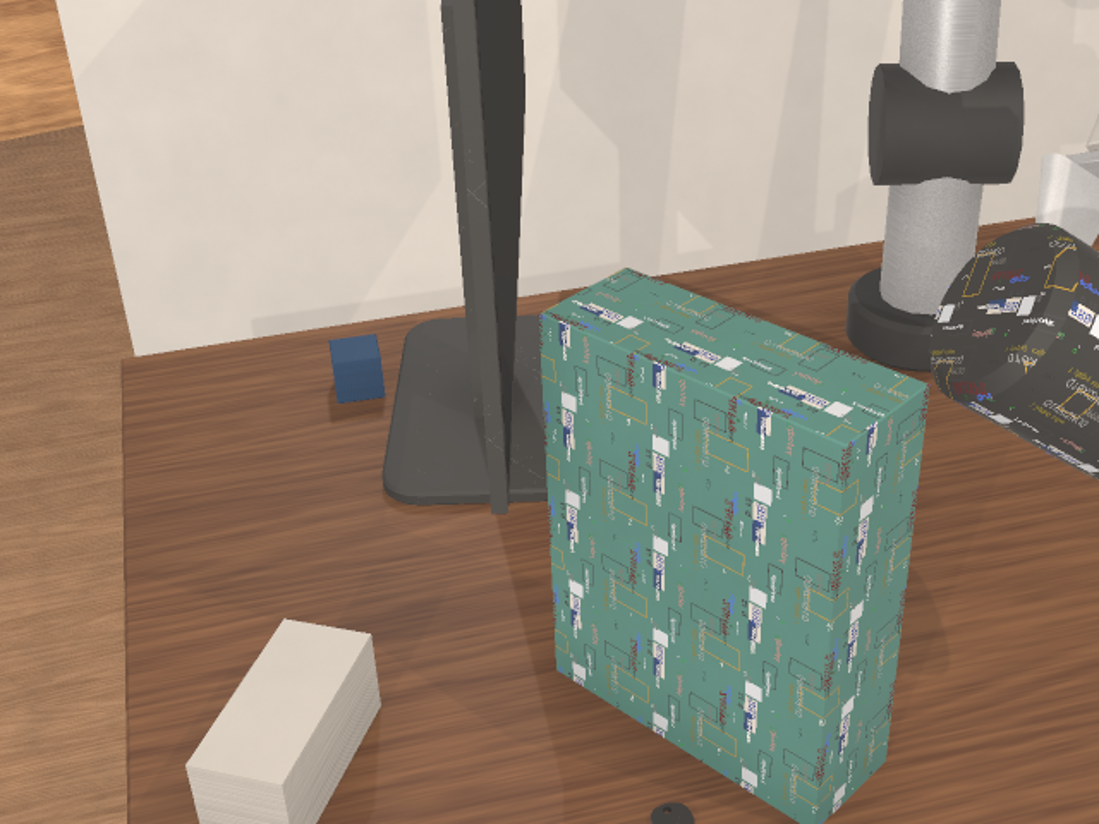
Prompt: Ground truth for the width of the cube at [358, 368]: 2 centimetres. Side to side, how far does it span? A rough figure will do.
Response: 2 centimetres

